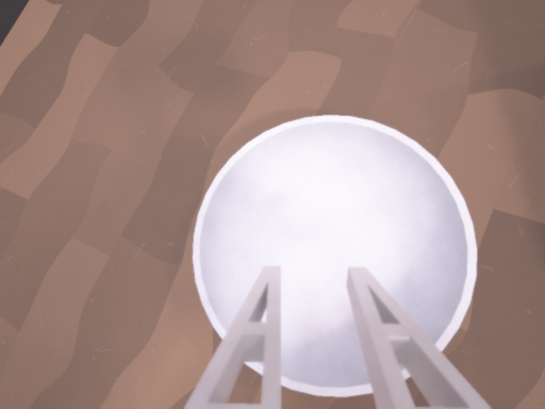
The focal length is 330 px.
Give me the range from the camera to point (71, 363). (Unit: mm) 173
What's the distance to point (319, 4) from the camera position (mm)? 195
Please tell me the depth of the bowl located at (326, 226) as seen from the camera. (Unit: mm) 160
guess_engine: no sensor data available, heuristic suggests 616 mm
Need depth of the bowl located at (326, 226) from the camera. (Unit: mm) 160
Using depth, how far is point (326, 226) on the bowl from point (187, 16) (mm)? 164
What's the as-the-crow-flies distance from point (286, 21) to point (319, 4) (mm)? 22
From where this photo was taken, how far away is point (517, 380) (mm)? 135
